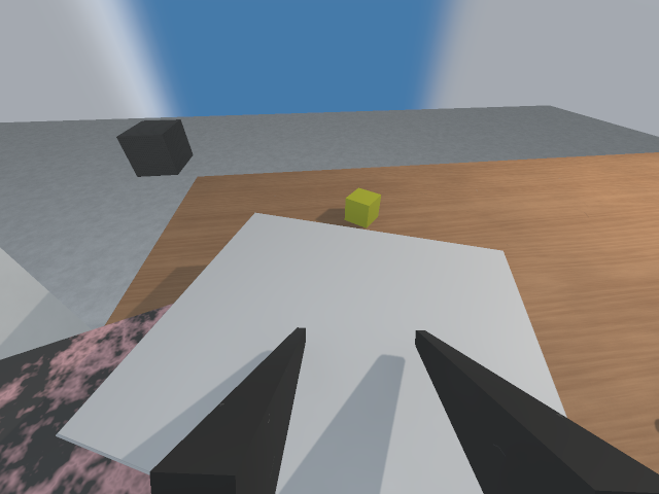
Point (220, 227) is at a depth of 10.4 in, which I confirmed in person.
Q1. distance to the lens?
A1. 10.4 in.

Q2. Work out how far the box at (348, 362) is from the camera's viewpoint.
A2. 4.2 in.

